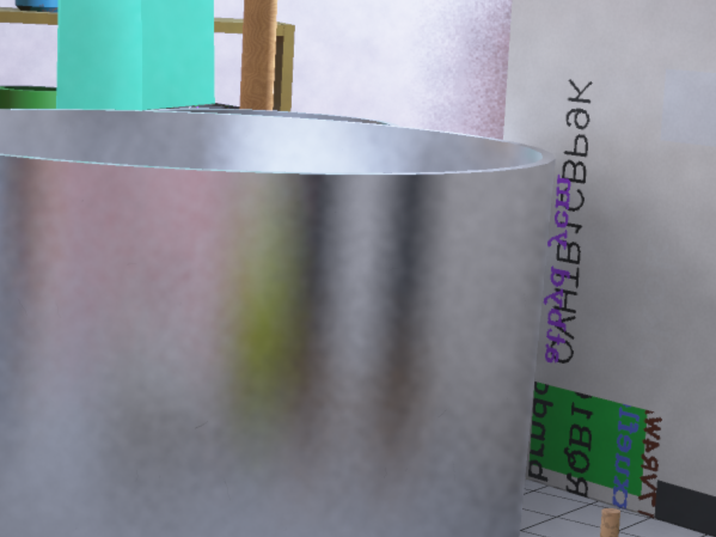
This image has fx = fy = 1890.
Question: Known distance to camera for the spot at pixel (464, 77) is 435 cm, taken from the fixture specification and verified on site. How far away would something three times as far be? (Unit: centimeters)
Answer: 1305 centimeters

